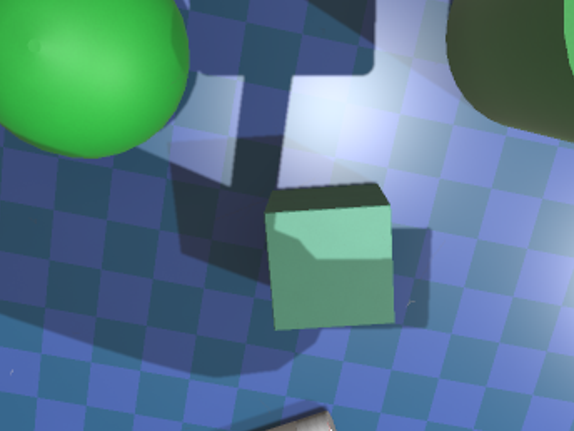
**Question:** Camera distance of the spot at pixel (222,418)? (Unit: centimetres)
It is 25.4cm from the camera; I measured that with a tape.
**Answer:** 25.4cm

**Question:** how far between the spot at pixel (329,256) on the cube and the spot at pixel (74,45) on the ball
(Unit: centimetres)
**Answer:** 9.5cm

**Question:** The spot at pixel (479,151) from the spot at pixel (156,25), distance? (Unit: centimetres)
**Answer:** 12.3cm

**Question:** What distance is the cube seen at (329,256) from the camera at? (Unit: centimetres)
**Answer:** 19.5cm

